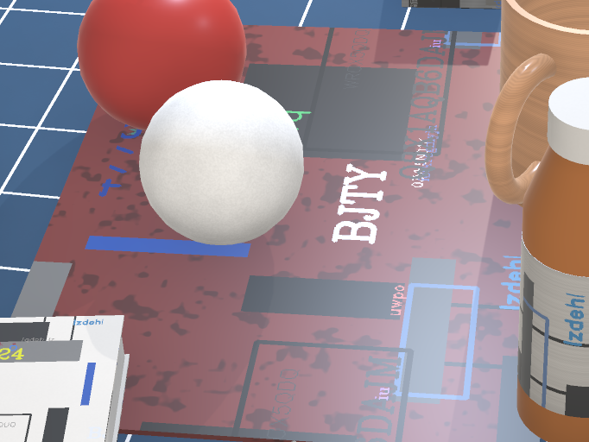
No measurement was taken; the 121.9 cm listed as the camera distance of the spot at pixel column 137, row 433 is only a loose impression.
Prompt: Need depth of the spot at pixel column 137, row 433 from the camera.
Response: 64.1 cm

